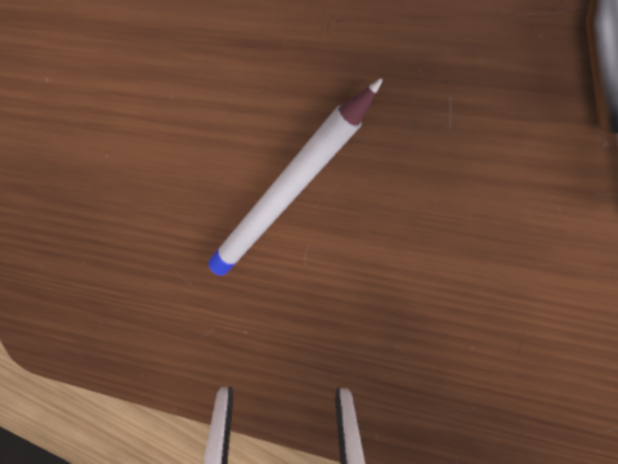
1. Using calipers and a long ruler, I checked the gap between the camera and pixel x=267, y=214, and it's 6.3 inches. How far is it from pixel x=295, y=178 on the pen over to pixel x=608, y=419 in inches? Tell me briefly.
Straight line: 6.1 inches.
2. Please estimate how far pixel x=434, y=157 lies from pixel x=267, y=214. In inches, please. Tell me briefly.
Straight line: 2.2 inches.
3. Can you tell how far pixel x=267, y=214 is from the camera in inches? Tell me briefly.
Depth: 6.3 inches.
